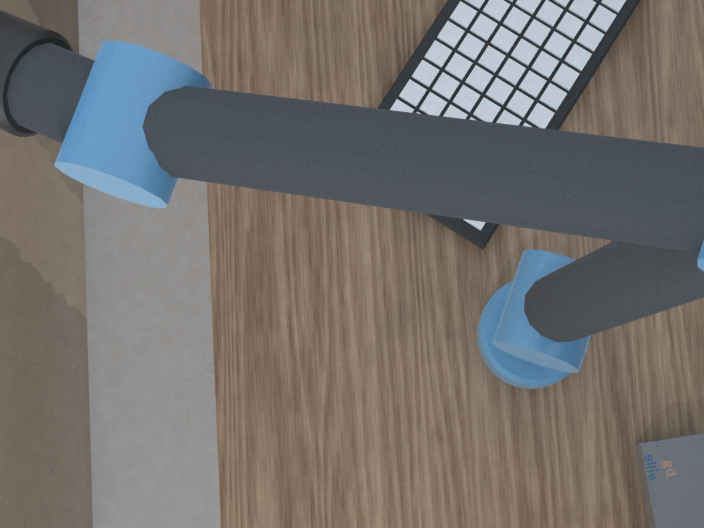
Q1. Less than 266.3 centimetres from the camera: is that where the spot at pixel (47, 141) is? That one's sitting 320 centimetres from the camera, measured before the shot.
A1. nope

